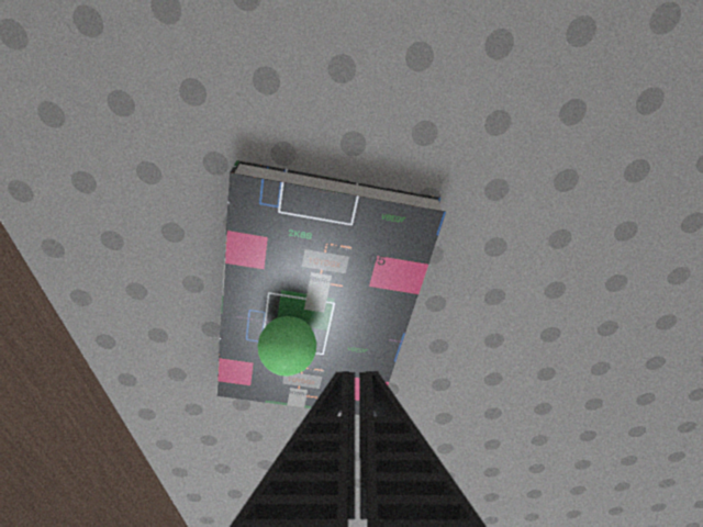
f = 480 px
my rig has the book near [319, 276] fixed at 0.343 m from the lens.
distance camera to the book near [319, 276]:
0.343 m
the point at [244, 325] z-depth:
0.368 m
